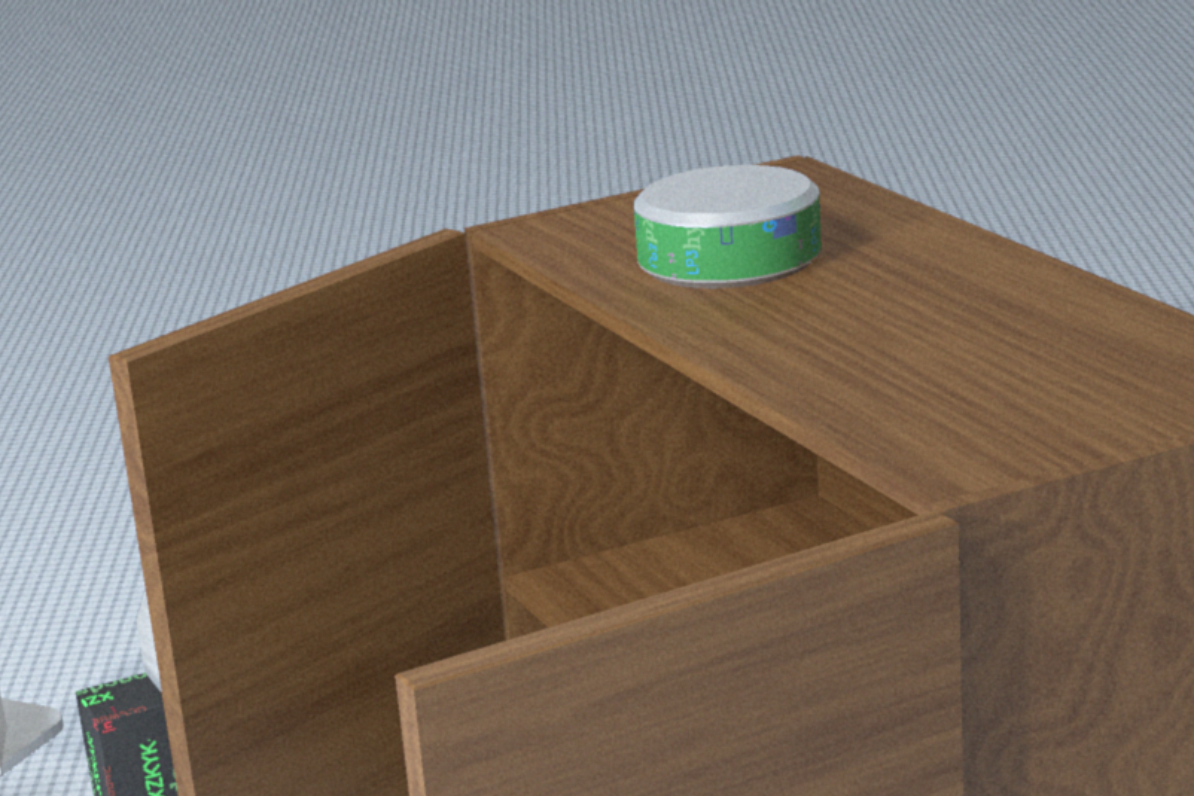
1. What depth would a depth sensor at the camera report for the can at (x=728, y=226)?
The depth of the can at (x=728, y=226) is 118.4cm.
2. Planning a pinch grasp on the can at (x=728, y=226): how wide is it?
The physical width of the can at (x=728, y=226) comes out to 8.3cm.
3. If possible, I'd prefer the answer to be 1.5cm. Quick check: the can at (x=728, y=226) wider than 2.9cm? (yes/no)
yes
